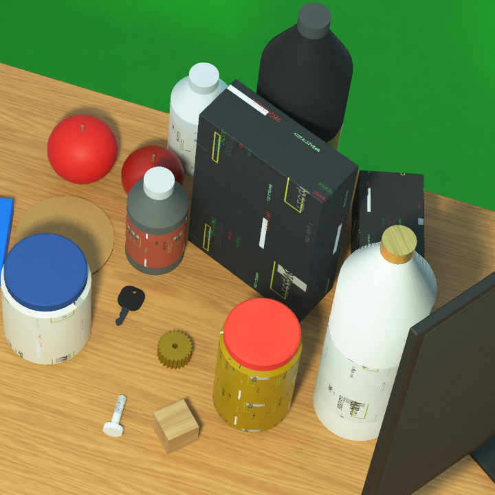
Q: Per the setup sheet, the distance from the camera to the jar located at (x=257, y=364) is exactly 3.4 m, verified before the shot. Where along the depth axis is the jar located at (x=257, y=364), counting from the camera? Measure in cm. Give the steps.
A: Distance ≈ 340.0 cm (as stated)
So the depth is 340.0 cm.
